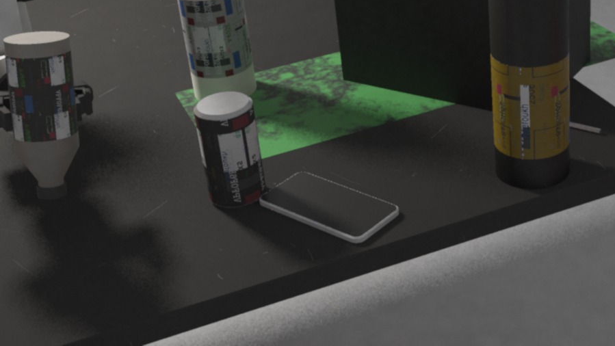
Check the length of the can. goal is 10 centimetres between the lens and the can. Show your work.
Depth ≈ 114.9 cm
Opposite edges: (220, 92), (239, 207)
Span in pixels = √((239 − 220)² + (207 − 92)²) = 117 px
Focal length ≈ 1010 px
Actual span = depth × span in pixels ÷ focal length = 114.9 × 117 ÷ 1010 = 13.3 cm
